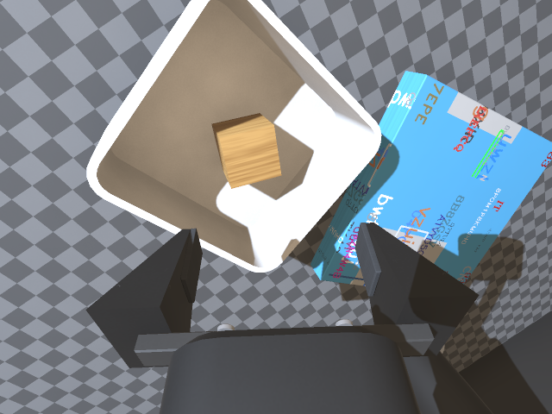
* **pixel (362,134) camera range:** 21.4 centimeters
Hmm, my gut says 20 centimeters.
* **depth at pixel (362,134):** 21.4 centimeters
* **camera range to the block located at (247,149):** 20 centimeters
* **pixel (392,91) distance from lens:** 25.3 centimeters
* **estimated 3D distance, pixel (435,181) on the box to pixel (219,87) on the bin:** 18.8 centimeters
